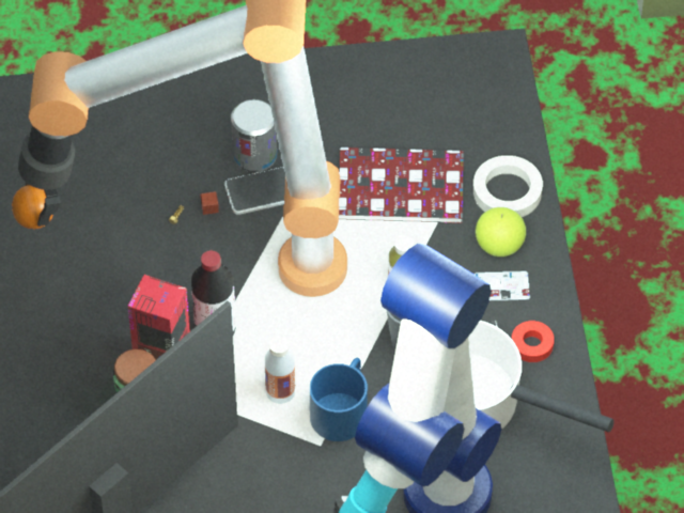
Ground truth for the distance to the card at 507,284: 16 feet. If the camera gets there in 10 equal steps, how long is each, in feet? 1.6 feet
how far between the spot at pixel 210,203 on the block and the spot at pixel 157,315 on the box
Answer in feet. 1.3 feet
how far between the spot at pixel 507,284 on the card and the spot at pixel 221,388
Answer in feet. 2.1 feet
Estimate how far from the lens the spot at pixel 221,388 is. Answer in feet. 14.7 feet
